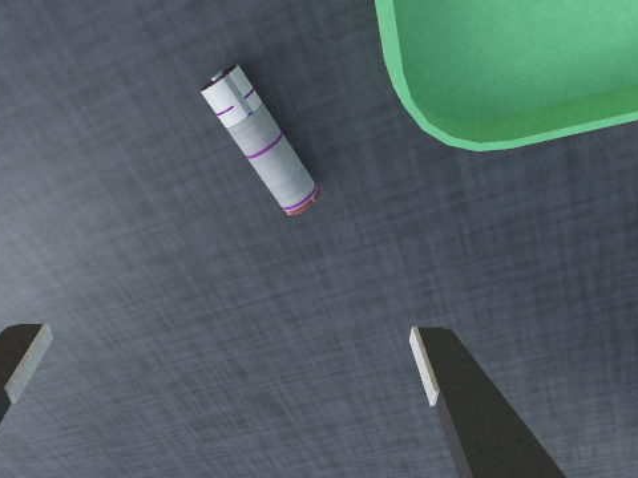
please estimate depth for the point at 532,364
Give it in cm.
28
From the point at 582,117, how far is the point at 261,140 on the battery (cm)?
12
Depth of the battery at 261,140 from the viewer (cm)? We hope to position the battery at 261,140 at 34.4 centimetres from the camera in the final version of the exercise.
18.8
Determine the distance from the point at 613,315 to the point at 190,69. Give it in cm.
24.4
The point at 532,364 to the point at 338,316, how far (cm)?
11.6
